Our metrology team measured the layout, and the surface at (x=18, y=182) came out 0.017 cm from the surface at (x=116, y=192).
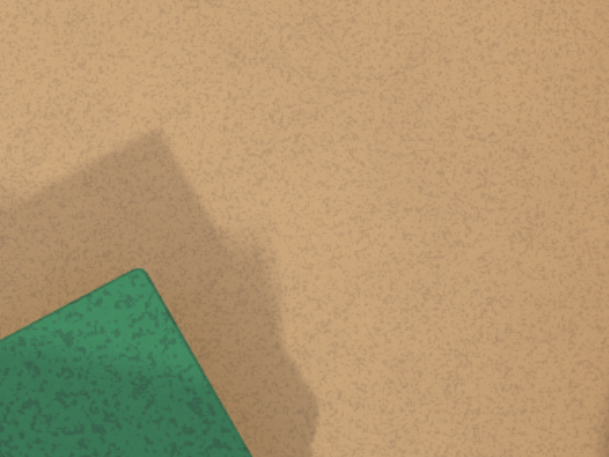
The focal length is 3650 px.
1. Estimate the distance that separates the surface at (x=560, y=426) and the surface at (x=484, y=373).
2.7 cm.
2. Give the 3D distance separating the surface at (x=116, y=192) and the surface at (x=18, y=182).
0.017 cm can't be right. It looks like about 2.9 cm.
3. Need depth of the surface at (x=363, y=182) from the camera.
107.8 cm.
